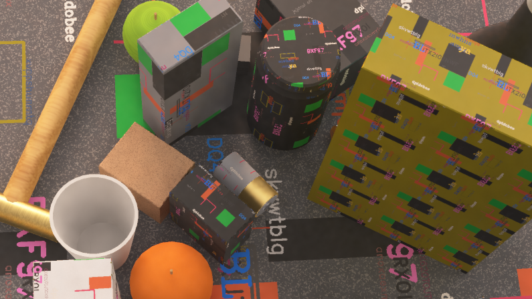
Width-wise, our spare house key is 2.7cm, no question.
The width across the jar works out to 7.4cm.
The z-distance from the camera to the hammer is 89.8cm.
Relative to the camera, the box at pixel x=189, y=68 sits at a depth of 80.1cm.
